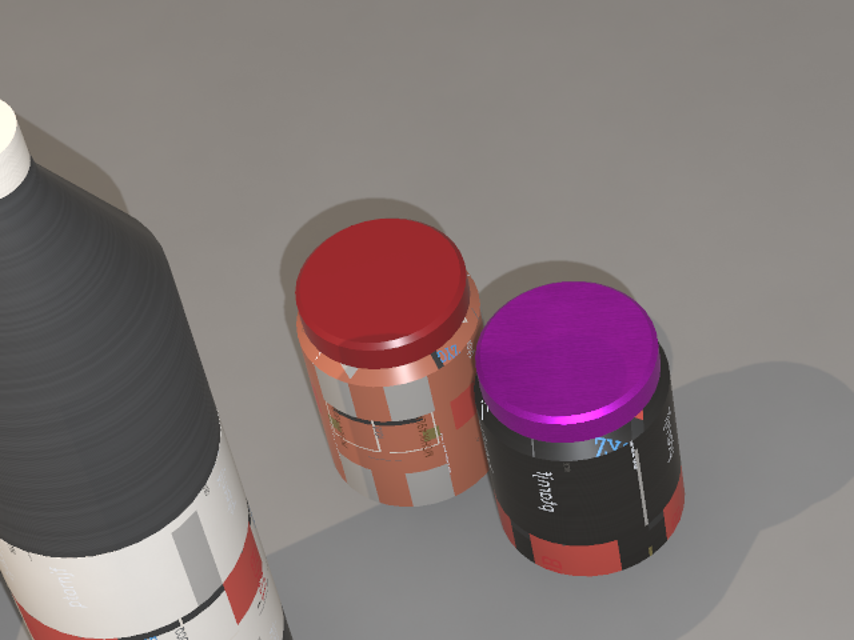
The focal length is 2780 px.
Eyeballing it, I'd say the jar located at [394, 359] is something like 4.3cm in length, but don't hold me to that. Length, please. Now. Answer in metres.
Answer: 0.115 m.
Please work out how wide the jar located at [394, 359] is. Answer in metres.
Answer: 0.063 m.
